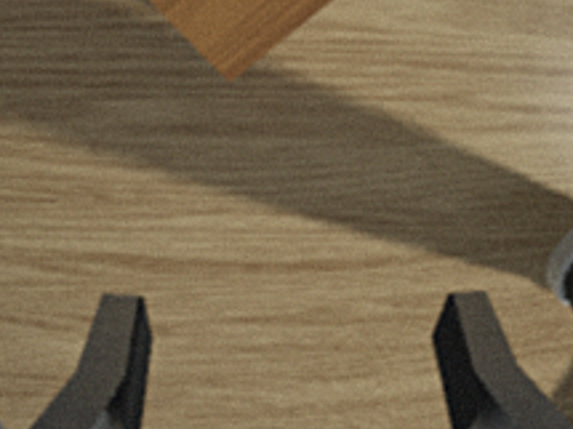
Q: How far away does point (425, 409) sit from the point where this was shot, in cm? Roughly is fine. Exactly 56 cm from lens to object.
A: 56 cm.
